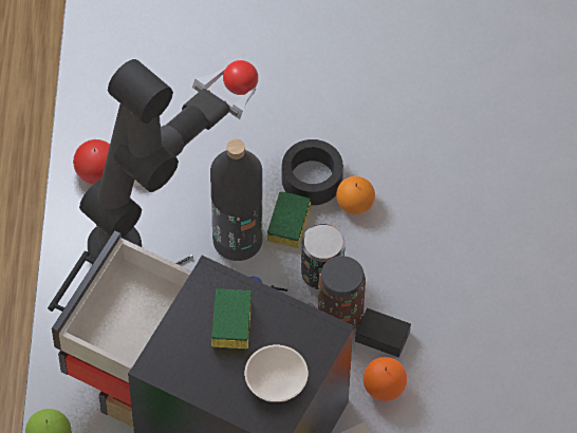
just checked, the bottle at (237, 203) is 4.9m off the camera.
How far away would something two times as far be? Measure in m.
9.8m.
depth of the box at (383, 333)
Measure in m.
Roughly 5m.
